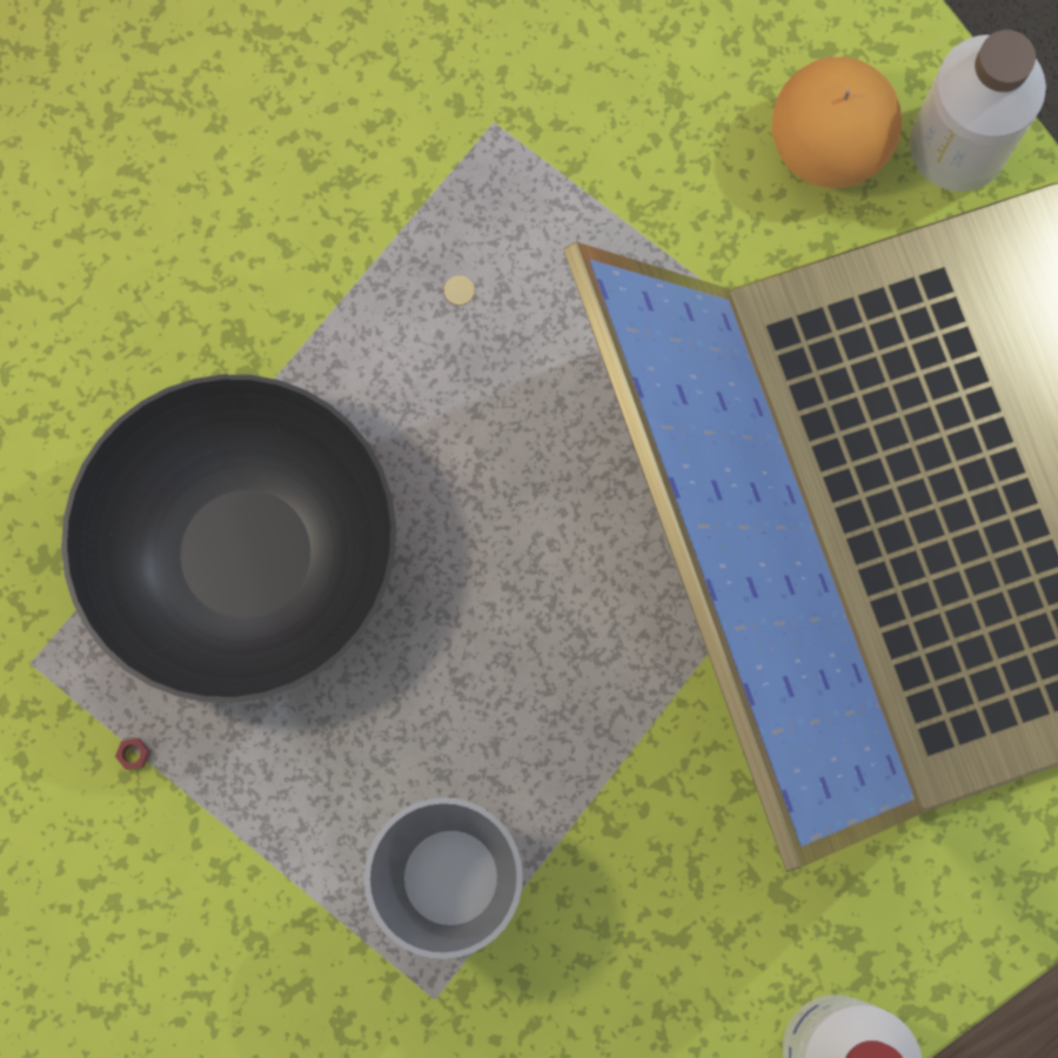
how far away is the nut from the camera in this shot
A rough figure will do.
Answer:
41 in
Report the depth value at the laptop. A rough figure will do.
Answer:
42 in
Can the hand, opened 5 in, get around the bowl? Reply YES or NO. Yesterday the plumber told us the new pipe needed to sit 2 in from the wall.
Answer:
NO
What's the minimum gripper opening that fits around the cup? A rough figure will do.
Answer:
3 in
